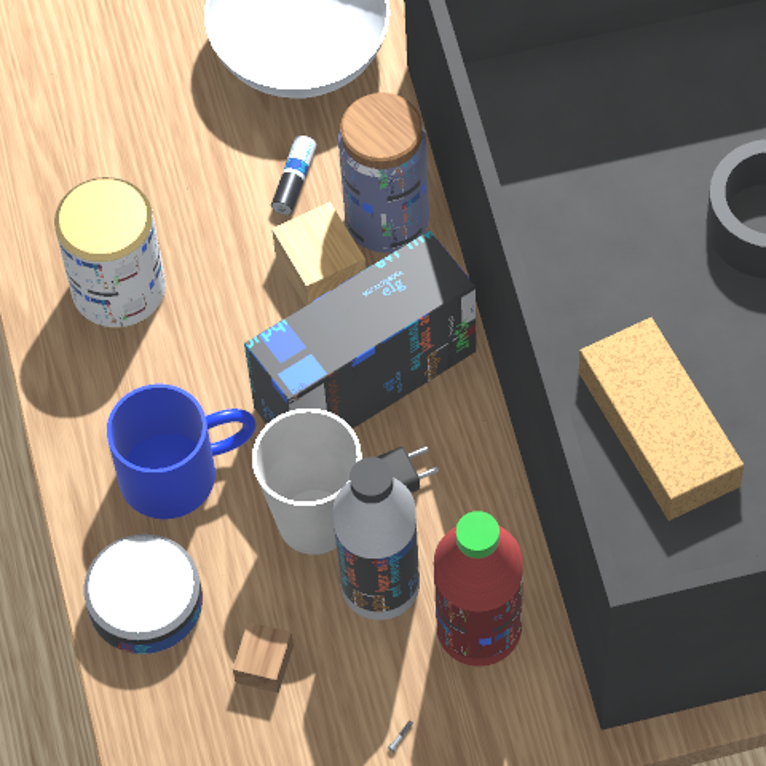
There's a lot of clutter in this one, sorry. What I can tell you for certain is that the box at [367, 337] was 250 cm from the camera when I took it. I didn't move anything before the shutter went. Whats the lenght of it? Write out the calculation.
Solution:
Distance from the camera = 250.0 cm (as stated)
Edge pixels: (258, 410), (470, 281)
Size in pixels = √((470 − 258)² + (410 − 281)²) = 248 px
Focal length ≈ 3020 px
Actual size = distance from the camera × size in pixels / focal length = 250.0 × 248 / 3020 = 20.5 cm
